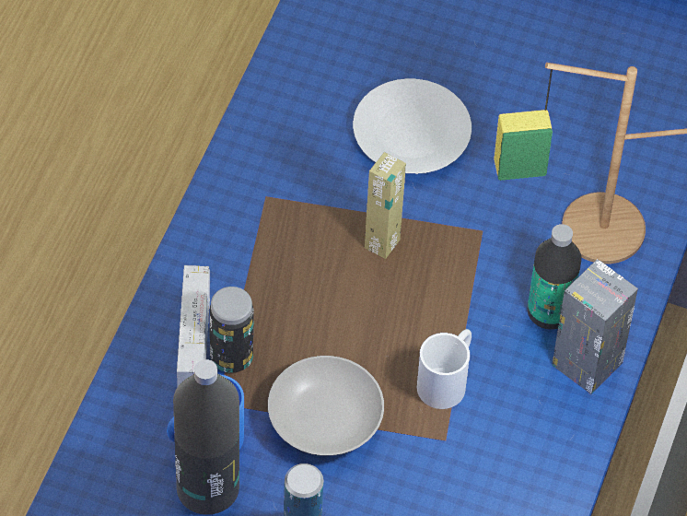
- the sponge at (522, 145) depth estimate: 13 ft
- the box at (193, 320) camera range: 13 ft
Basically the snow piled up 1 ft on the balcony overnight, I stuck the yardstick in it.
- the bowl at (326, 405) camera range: 13 ft
